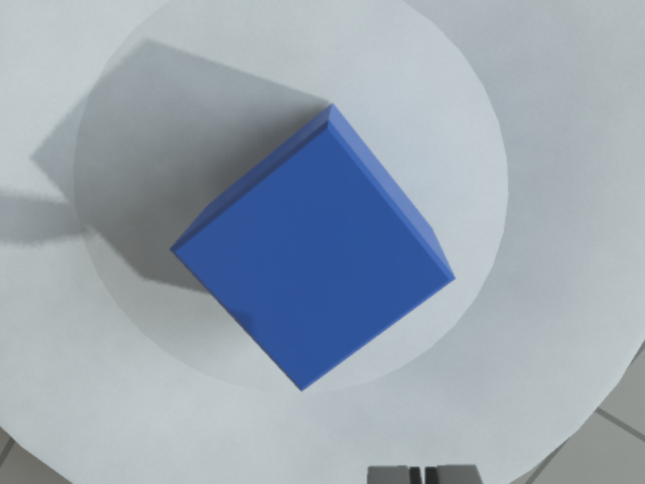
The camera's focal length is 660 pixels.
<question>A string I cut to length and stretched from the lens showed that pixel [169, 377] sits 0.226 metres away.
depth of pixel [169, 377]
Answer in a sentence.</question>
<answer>Measured from the camera, pixel [169, 377] is 0.226 metres away.</answer>
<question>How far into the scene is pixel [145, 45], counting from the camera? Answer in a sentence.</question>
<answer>Relative to the camera, pixel [145, 45] sits at a depth of 0.197 metres.</answer>
